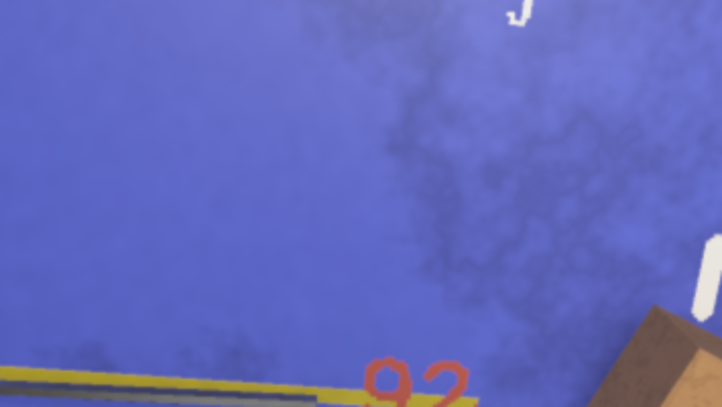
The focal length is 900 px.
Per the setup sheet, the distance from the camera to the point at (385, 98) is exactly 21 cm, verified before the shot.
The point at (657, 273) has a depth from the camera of 22.4 cm.
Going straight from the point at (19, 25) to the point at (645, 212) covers 15.3 cm.
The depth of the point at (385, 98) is 21 cm.
